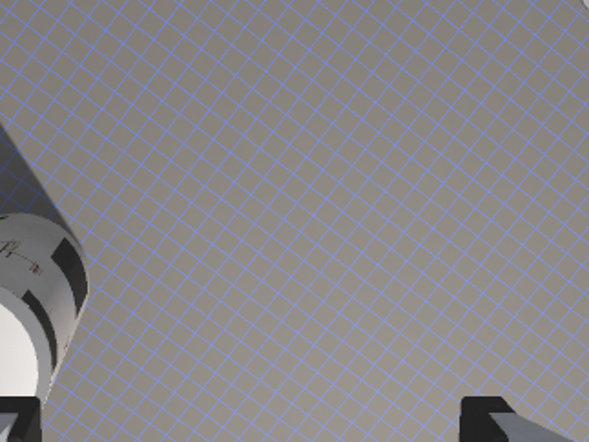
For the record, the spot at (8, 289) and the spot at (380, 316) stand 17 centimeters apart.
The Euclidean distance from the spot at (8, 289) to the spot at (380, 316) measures 17 centimeters.
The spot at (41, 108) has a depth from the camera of 32.9 centimeters.
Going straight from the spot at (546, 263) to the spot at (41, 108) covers 21.6 centimeters.
